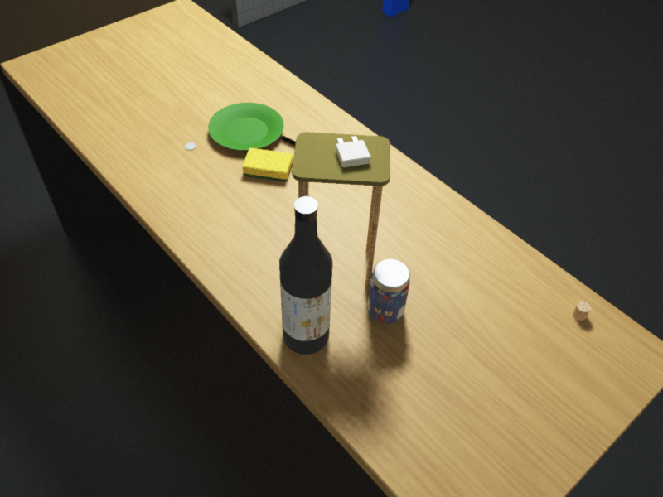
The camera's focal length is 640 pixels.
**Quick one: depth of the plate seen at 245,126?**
138.5 cm

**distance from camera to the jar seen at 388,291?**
99.6 cm

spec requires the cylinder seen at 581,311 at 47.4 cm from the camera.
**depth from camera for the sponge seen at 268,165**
127.2 cm

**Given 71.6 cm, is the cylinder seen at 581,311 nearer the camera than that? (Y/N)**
N

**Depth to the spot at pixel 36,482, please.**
148.8 cm

